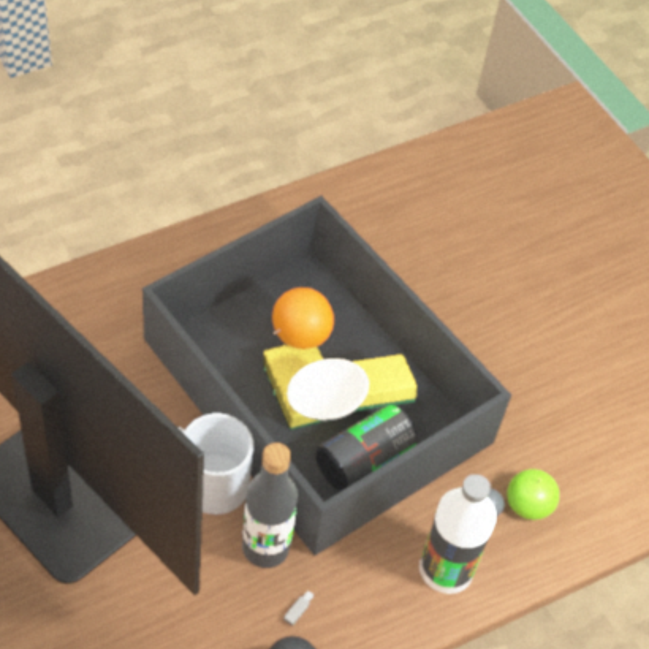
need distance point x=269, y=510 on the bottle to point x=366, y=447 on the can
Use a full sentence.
Going straight from point x=269, y=510 on the bottle to point x=366, y=447 on the can covers 0.2 metres.
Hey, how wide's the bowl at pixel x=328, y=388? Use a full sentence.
The physical width of the bowl at pixel x=328, y=388 comes out to 0.1 metres.
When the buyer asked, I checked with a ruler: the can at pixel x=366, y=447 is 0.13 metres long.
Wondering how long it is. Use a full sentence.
The span of the can at pixel x=366, y=447 along its longest direction is 0.13 metres.
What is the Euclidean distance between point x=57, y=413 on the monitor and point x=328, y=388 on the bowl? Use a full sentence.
In the real scene, point x=57, y=413 on the monitor and point x=328, y=388 on the bowl are separated by 0.39 metres, point to point.
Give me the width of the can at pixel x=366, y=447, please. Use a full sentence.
Edge to edge, the can at pixel x=366, y=447 spans 0.06 metres.
